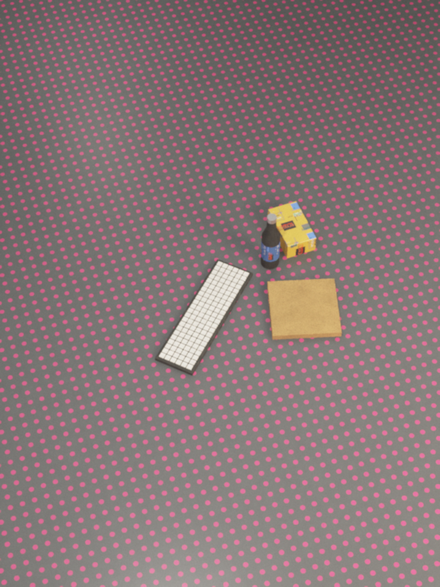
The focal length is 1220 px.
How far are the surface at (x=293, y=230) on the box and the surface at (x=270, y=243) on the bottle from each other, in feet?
0.5 ft

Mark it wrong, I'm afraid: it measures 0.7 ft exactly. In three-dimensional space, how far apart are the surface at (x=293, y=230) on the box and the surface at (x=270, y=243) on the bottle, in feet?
0.7 ft

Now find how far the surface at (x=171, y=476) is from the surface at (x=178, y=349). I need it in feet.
1.9 ft

